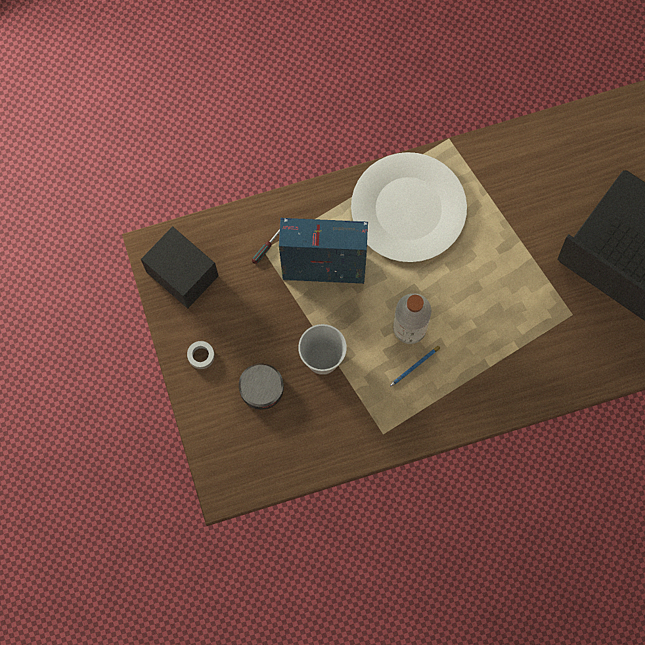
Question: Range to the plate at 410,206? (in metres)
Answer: 2.81

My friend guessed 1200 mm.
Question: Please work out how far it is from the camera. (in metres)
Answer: 2.81

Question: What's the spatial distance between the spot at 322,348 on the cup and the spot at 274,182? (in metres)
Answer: 0.91

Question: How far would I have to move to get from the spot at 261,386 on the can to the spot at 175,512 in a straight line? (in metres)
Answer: 0.77

